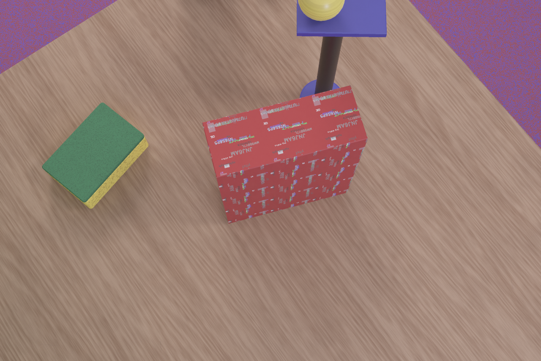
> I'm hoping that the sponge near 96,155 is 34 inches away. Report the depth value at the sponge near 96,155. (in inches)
Around 34.6 inches
